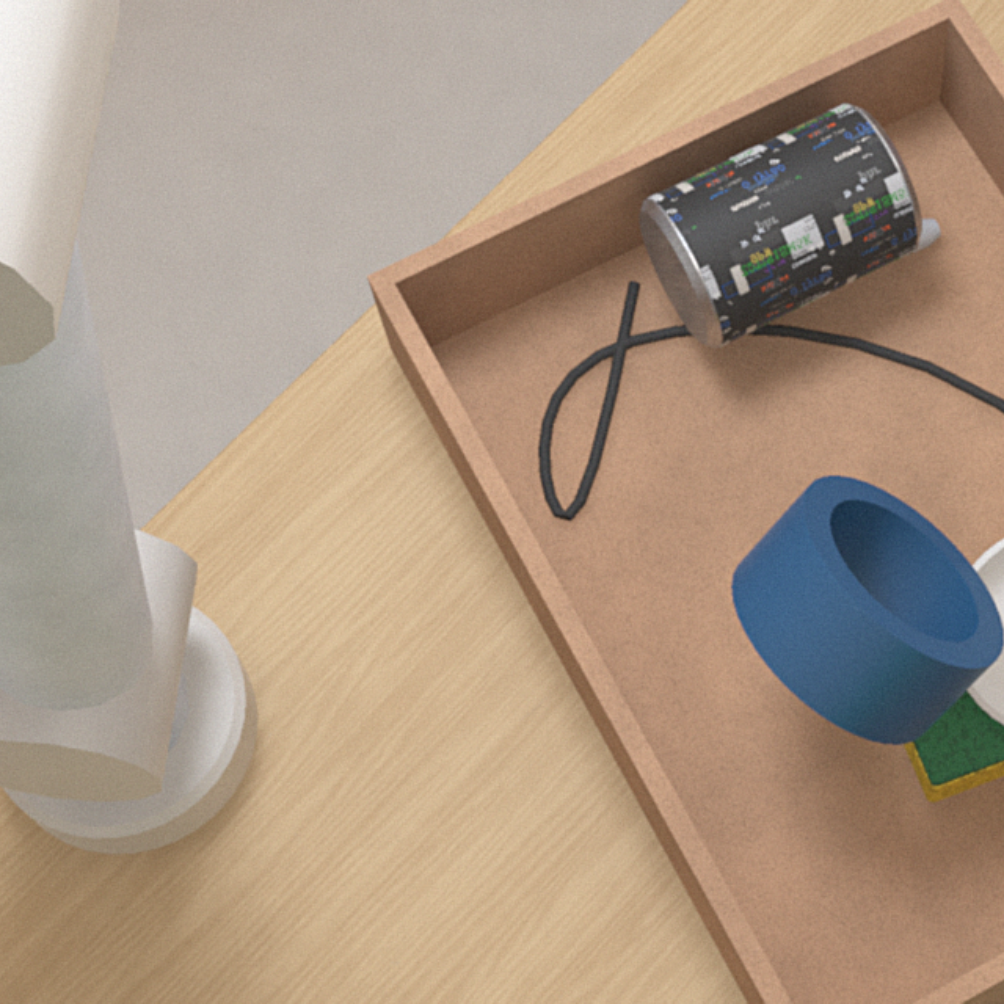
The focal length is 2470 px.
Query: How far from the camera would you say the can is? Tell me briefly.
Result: Estimated at 108cm.
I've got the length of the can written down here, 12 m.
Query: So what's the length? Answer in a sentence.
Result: I think there's been a mix-up: it looks like 12cm, not 12 m.
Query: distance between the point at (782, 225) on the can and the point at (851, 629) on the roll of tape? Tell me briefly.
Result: Straight line: 22cm.
